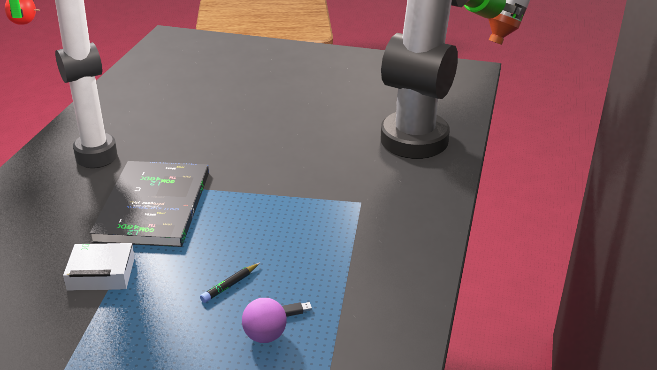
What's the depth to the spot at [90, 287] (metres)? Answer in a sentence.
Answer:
The distance from the camera to the spot at [90, 287] is 1.102 m.
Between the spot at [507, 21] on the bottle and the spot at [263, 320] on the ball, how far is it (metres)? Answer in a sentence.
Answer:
The distance from the spot at [263, 320] on the ball to the spot at [507, 21] on the bottle is 0.973 m.
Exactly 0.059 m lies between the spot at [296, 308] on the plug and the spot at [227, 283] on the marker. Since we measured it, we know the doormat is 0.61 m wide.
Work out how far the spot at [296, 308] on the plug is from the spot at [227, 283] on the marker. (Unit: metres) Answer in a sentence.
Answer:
The vector from the spot at [296, 308] on the plug to the spot at [227, 283] on the marker has a length of 0.059 m.
